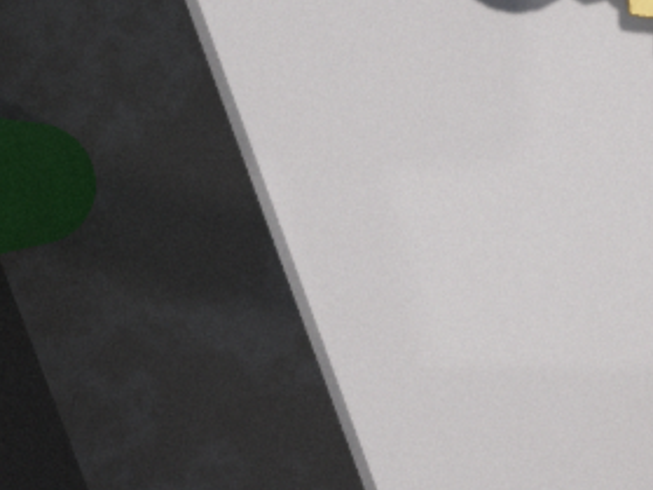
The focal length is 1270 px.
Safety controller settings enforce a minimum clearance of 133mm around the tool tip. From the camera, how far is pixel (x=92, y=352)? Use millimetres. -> About 956mm
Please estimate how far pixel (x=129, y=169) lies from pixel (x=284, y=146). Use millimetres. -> About 770mm
